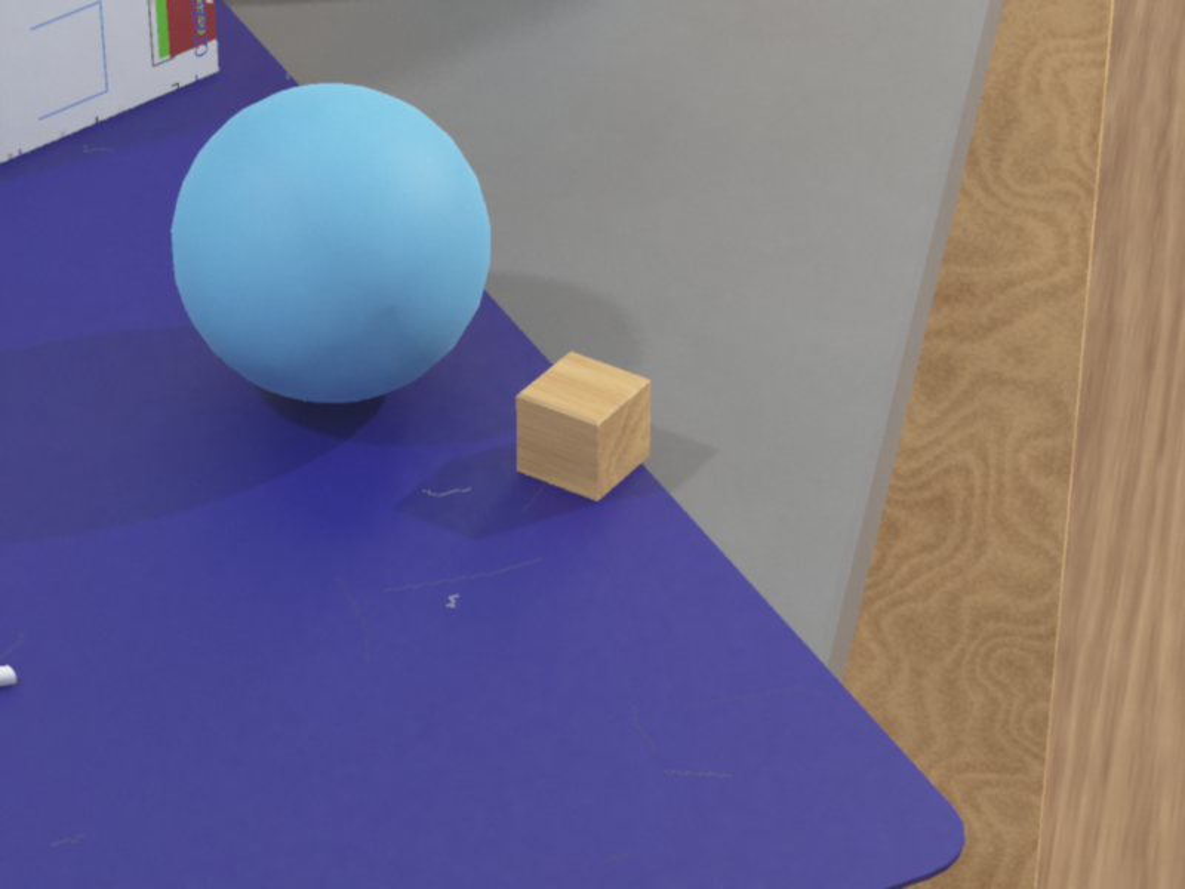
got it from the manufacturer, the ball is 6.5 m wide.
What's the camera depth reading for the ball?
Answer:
78.4 cm
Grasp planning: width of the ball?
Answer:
That 6.5 m doesn't fit this picture. I'd estimate 6.5 cm.
